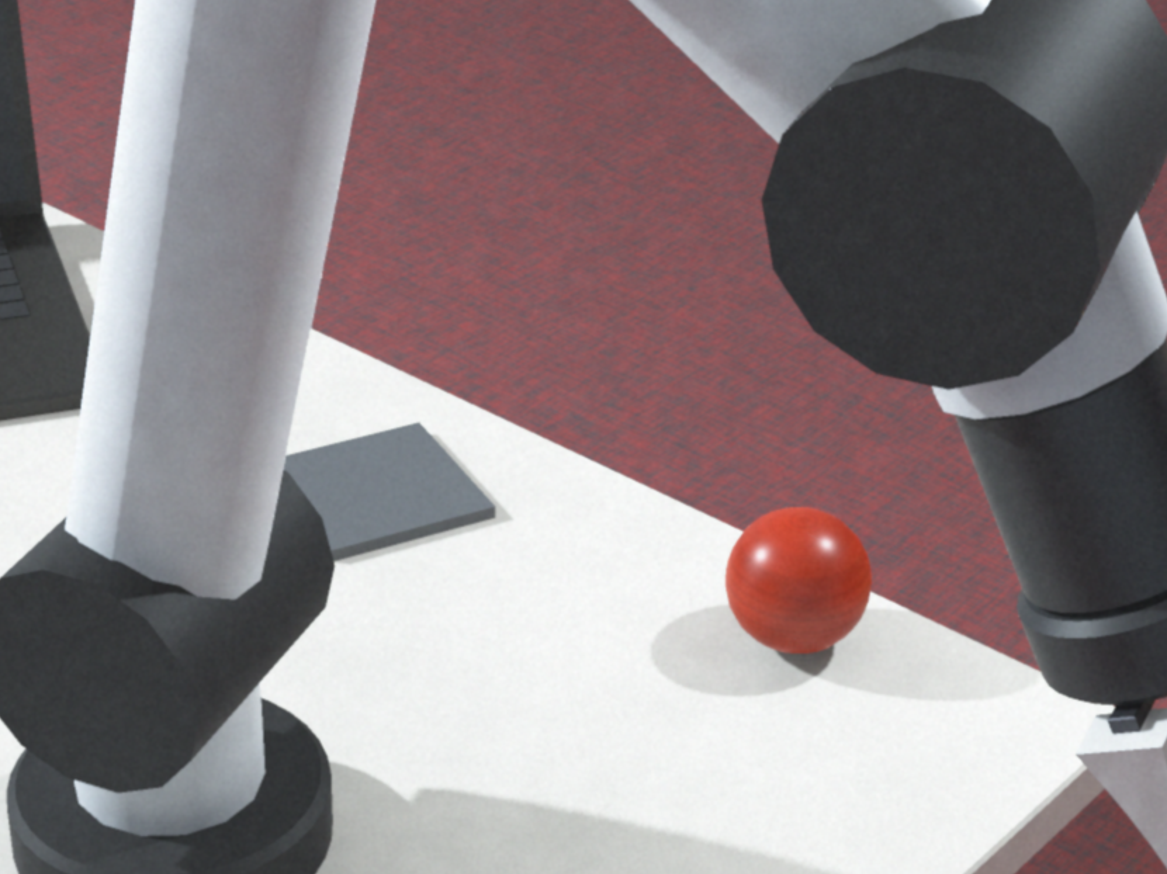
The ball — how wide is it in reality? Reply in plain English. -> The true width of the ball is 0.068 metres.
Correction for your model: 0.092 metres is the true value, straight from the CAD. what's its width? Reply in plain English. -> The ball measures 0.092 metres across.
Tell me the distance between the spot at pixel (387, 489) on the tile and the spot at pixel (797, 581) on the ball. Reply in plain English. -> From the spot at pixel (387, 489) on the tile to the spot at pixel (797, 581) on the ball it is 0.335 metres.
